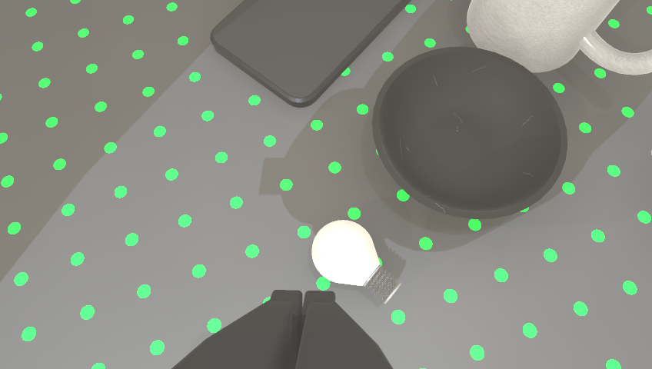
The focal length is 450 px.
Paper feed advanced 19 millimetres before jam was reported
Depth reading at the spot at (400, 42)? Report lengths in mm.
About 254 mm.
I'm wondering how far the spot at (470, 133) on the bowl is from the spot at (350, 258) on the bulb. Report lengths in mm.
Straight line: 95 mm.
